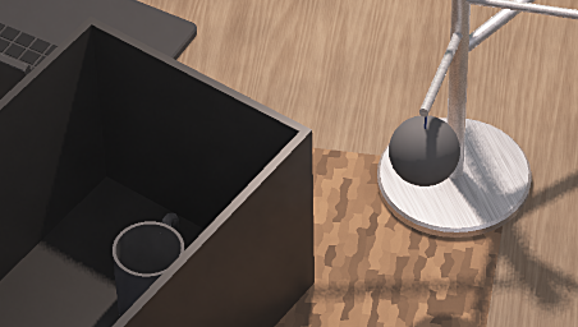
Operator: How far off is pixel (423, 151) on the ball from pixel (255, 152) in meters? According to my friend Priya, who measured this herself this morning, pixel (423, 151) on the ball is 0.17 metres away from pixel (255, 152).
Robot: 0.17 metres
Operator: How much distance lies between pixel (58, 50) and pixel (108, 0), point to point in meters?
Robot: 0.35 metres
